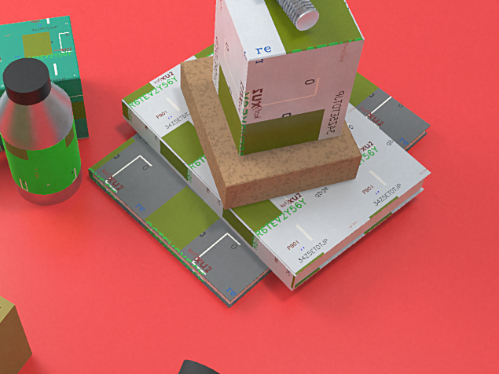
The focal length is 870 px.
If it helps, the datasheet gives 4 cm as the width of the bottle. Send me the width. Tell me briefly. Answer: 4 cm wide.
